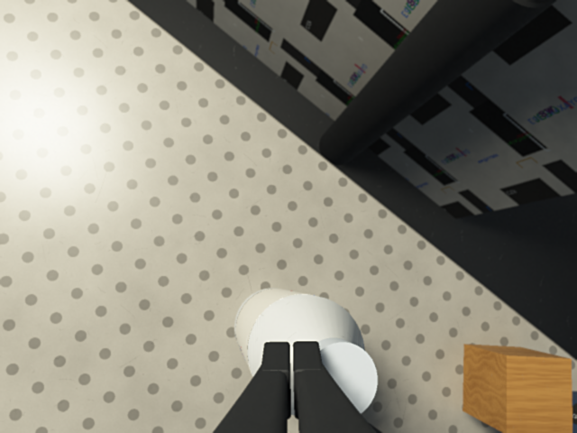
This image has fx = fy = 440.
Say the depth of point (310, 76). 95.5 centimeters
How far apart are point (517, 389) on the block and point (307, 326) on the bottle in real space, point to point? 21.7 centimeters
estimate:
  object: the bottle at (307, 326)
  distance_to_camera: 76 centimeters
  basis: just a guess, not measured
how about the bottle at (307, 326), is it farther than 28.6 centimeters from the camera nope
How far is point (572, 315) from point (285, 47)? 96.3 centimeters
